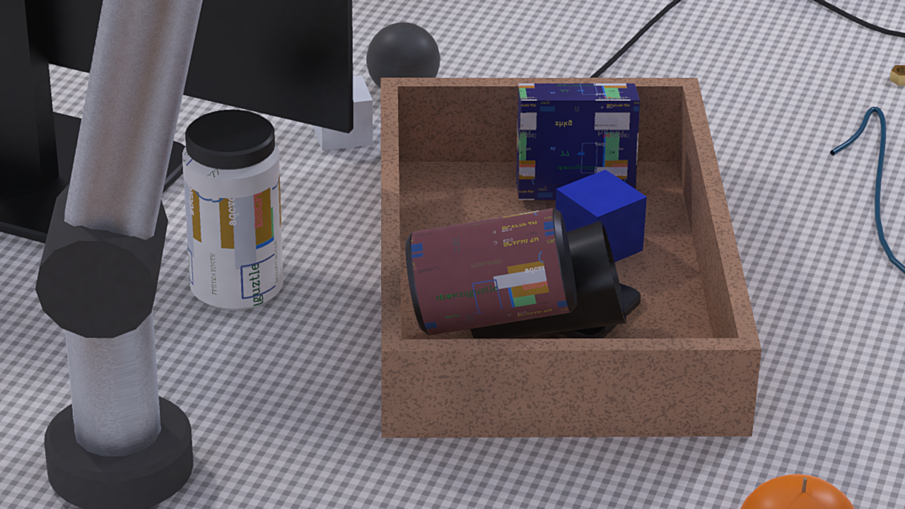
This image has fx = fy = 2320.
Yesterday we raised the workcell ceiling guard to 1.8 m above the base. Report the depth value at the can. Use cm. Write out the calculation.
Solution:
True size ≈ 7.3 cm
Endpoints: (481, 220), (498, 324)
Size in the image = sqrt((498 - 481)^2 + (324 - 220)^2) = 105 px
Distance = focal length * true size / size in the image = 2320 * 7.3 / 105 = 161.3 cm
